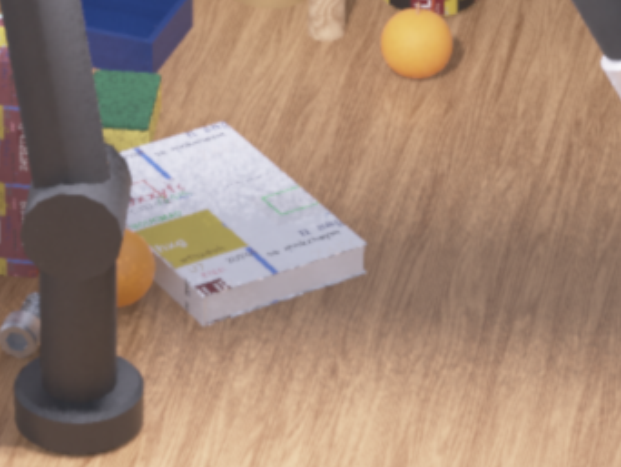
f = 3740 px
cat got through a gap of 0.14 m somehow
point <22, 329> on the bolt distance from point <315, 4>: 0.54 m
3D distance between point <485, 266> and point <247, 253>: 0.19 m
